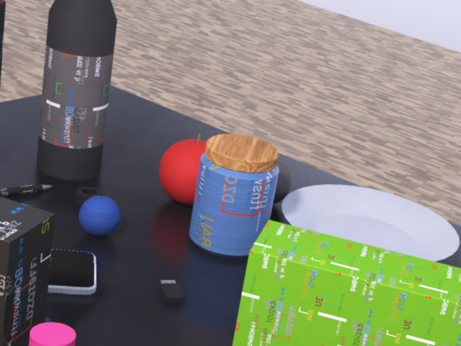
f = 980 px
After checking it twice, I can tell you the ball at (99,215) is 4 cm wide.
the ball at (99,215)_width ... 4 cm.
